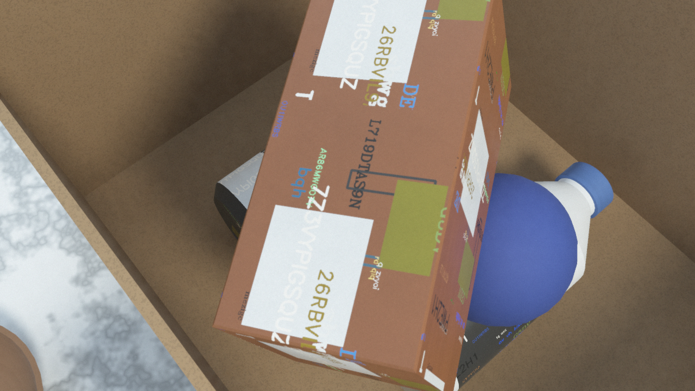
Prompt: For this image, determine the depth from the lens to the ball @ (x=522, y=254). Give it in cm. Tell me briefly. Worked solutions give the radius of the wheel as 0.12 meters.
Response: The ball @ (x=522, y=254) sits about 26.8 cm away.

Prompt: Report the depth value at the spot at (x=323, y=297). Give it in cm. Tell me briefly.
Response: Approximately 19.9 cm.

